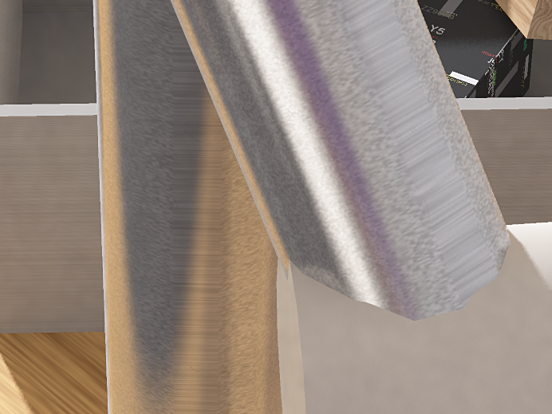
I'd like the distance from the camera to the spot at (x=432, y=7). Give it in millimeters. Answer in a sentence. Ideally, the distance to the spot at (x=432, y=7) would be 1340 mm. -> It's 1820 mm away.
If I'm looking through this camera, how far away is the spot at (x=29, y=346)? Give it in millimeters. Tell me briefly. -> 1703 mm.
